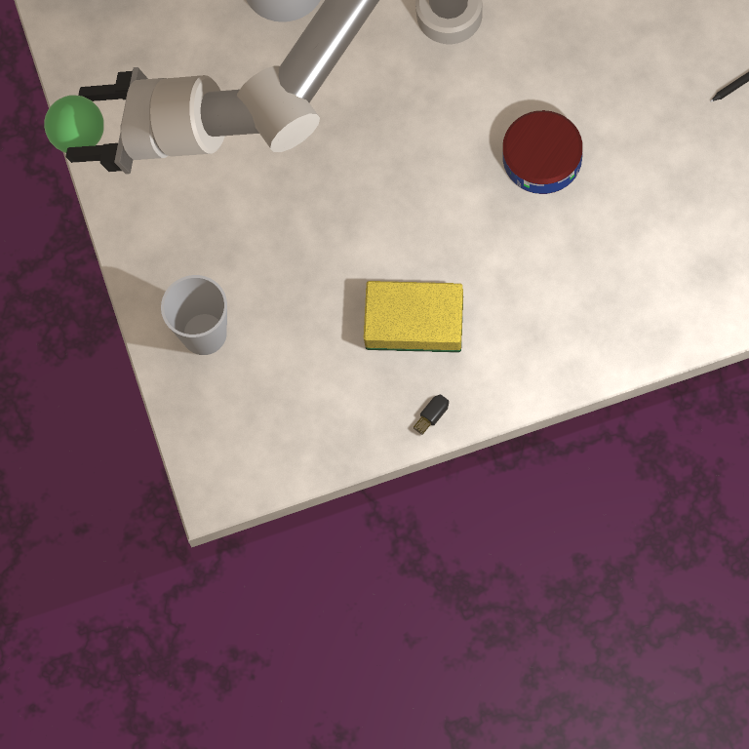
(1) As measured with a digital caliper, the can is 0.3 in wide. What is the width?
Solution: That 0.3 in doesn't fit this picture. I'd estimate 0.3 ft.
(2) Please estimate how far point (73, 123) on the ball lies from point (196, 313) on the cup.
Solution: roughly 1 ft
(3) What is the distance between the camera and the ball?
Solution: roughly 7.6 ft
